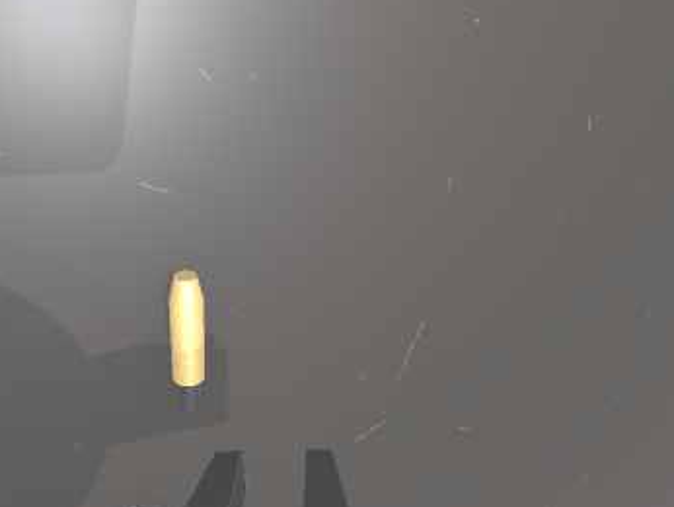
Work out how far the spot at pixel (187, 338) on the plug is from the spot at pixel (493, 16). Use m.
Straight line: 0.113 metres.
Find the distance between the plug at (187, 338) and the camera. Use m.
About 0.156 metres.
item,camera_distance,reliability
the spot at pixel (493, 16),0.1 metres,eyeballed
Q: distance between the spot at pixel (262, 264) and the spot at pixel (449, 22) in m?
roughly 0.077 metres
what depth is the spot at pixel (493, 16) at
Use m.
0.161 metres.
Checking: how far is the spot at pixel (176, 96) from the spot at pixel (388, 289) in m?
Roughly 0.086 metres in a straight line.
